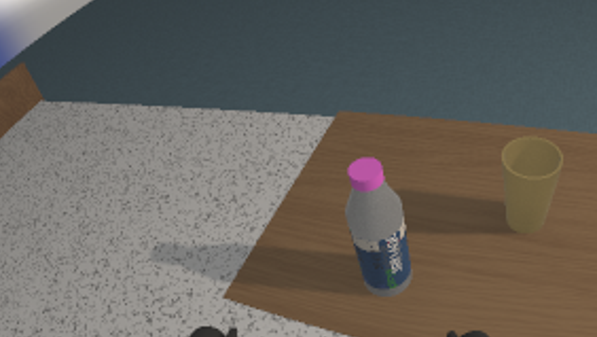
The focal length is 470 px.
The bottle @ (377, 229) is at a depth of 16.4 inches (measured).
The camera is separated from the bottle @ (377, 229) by 16.4 inches.
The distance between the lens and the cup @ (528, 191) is 17.4 inches.
